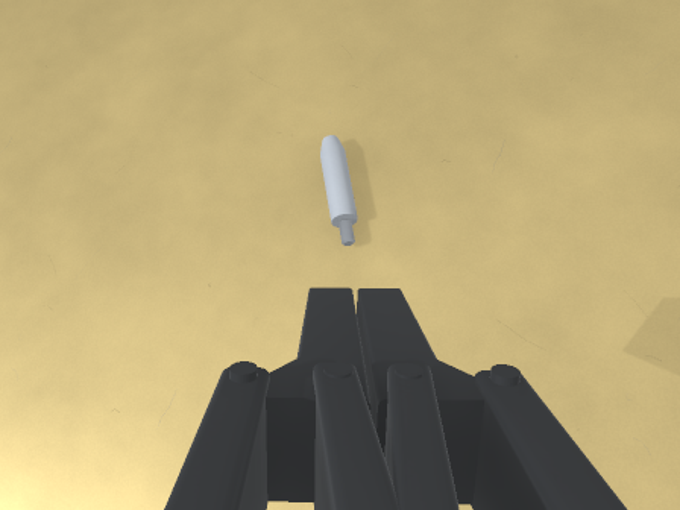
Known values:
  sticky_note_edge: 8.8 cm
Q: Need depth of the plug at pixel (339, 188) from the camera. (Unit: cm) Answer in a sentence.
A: It's roughly 26.8 cm from the lens.
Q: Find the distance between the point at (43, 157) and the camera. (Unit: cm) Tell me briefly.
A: Approximately 31.4 cm.
